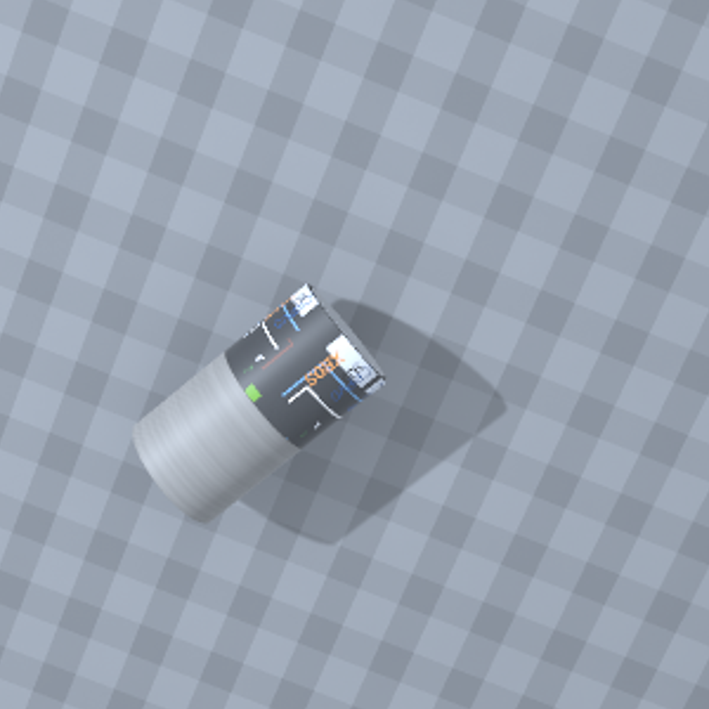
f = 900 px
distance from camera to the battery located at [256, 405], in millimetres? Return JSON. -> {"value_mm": 224}
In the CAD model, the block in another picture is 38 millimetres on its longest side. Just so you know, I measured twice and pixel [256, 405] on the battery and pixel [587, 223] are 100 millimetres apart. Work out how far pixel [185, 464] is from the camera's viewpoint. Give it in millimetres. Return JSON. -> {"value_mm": 215}
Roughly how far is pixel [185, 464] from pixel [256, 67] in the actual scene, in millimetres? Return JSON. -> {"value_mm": 102}
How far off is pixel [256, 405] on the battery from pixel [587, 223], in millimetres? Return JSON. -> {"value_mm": 100}
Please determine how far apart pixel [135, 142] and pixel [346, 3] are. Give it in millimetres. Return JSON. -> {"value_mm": 65}
